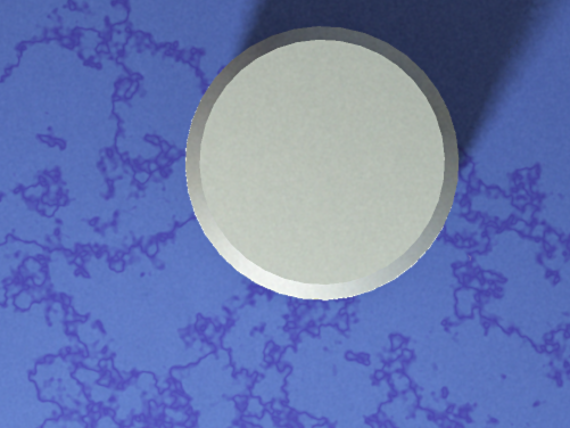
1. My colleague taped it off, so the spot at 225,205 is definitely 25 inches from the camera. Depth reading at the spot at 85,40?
29 inches
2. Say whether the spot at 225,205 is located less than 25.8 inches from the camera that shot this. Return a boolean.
True
